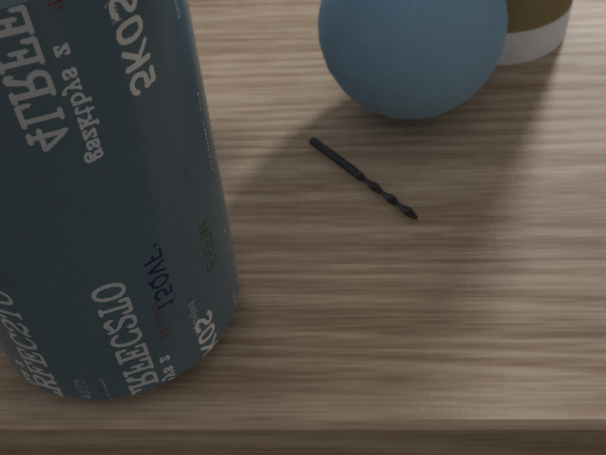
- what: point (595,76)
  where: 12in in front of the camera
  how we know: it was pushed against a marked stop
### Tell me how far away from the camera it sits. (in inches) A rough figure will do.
12

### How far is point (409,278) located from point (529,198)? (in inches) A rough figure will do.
2

